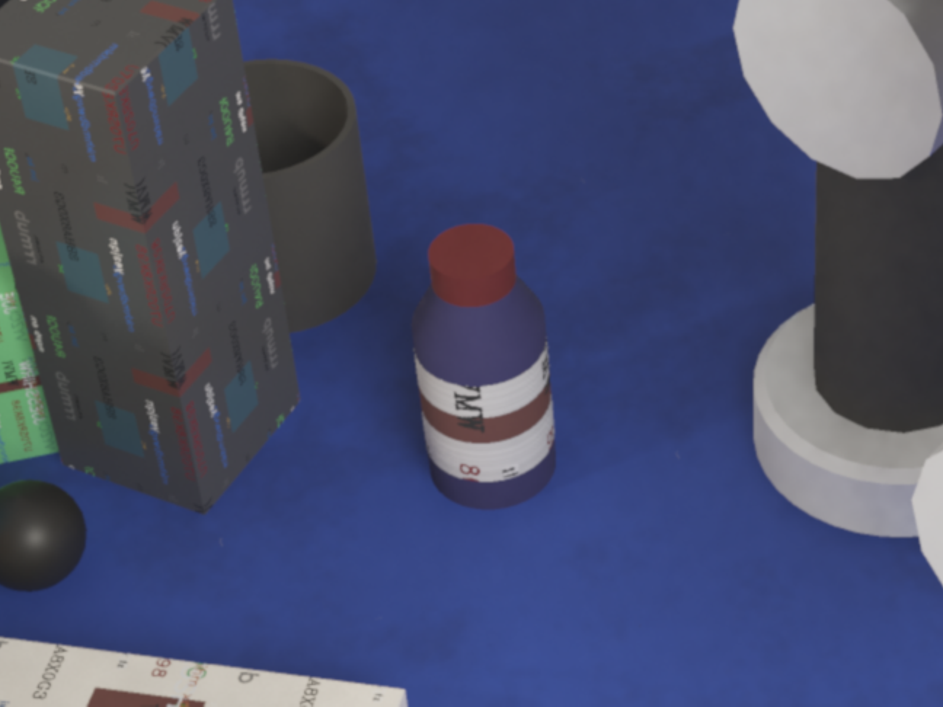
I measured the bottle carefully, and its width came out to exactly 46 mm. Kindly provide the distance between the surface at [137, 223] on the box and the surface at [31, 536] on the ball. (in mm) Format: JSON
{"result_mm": 124}
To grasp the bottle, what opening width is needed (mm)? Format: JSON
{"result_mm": 46}
